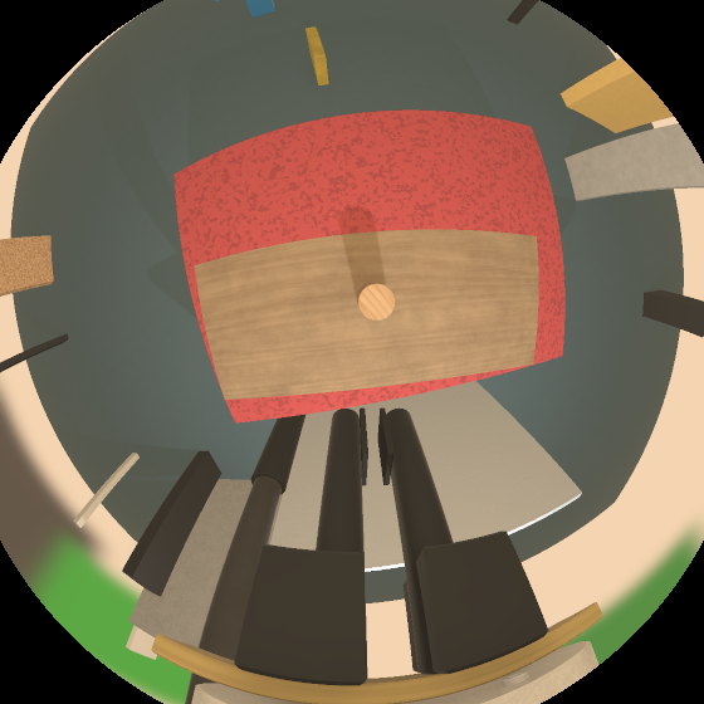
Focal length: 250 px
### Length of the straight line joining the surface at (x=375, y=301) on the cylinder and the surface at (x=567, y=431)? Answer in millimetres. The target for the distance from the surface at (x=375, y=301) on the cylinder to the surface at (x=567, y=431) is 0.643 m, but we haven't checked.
~2209 millimeters

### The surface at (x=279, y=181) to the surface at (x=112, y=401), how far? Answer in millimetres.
~2162 millimeters

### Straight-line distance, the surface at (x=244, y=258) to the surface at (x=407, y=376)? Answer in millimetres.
~368 millimeters

